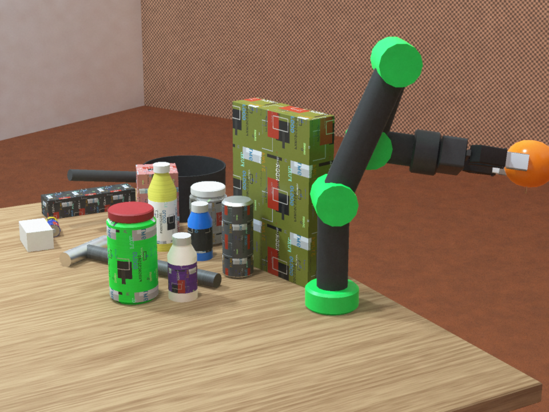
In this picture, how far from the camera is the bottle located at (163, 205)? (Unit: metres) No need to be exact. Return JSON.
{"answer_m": 1.9}

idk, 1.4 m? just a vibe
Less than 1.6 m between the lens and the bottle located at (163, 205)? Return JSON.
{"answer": false}

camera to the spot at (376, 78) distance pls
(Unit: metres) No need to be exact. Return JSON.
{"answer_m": 1.6}

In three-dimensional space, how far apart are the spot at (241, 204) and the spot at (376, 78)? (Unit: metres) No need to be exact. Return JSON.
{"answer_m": 0.3}

